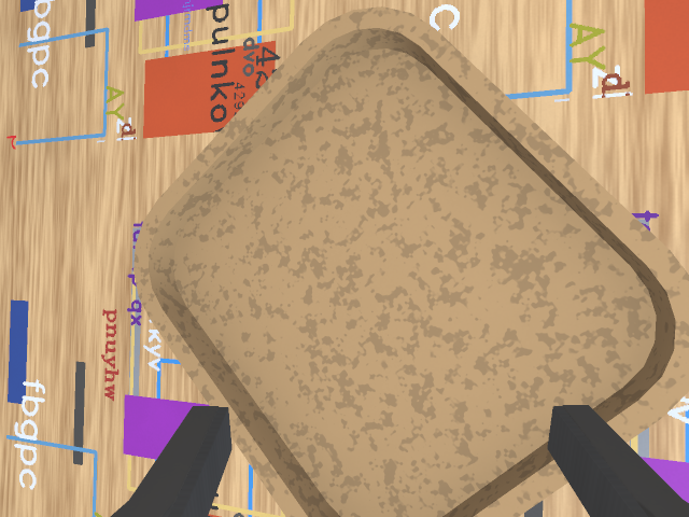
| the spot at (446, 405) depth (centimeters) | 15.5 |
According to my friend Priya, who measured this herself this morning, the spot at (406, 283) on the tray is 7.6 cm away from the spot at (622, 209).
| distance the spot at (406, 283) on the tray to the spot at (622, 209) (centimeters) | 7.6 |
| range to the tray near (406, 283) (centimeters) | 17.5 |
